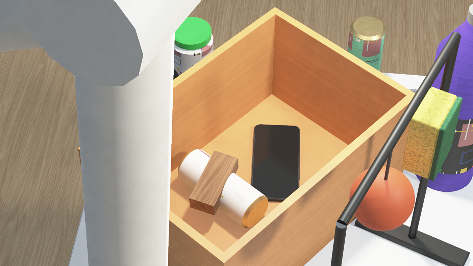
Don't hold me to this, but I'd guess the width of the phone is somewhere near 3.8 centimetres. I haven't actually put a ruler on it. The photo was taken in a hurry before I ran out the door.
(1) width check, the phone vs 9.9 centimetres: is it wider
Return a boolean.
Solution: false
